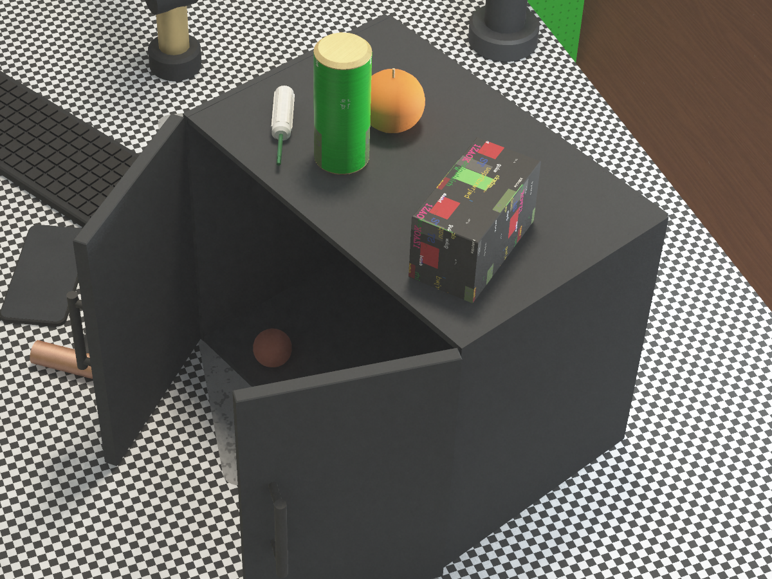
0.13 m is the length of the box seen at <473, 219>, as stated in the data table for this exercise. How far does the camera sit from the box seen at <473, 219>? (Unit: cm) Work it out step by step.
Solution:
Actual span ≈ 13.0 cm (as stated)
Endpoints: (425, 283), (520, 154)
Span in pixels = √((520 − 425)² + (283 − 154)²) = 160 px
Focal length ≈ 1680 px
Depth = focal length × actual span ÷ span in pixels = 1680 × 13.0 ÷ 160 = 136.5 cm
